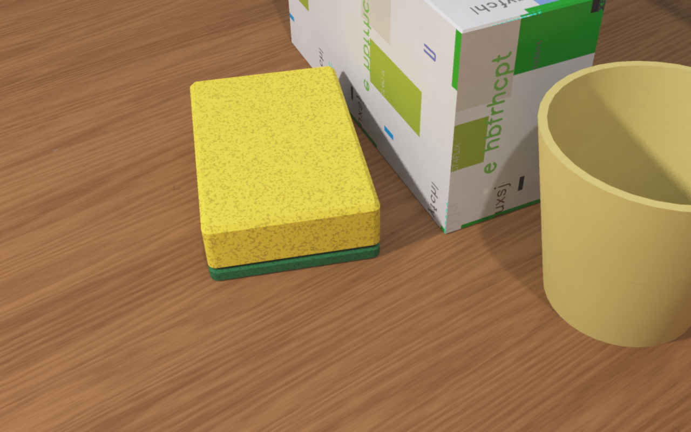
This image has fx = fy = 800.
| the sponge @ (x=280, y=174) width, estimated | 6.8 centimetres |
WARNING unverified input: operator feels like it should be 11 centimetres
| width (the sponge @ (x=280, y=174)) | 6.8 centimetres |
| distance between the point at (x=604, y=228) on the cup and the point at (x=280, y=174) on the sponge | 13.1 centimetres |
